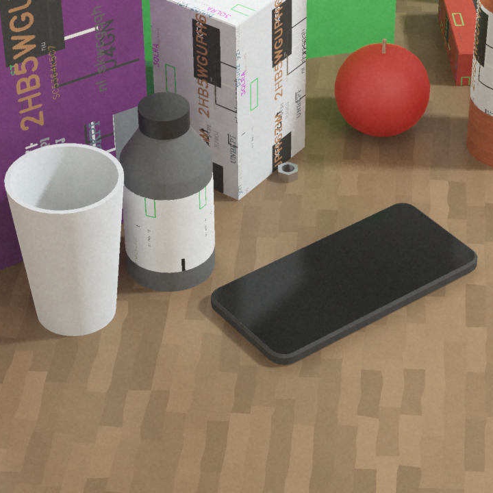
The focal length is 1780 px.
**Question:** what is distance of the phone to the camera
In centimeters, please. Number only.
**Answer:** 107.7

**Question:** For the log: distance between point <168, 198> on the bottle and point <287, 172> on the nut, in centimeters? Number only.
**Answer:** 14.8

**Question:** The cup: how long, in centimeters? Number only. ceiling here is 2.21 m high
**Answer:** 11.2

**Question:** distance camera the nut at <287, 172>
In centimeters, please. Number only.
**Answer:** 116.7

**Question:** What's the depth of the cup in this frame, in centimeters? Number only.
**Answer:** 99.1

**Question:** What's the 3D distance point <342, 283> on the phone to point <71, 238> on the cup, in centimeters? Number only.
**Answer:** 17.6

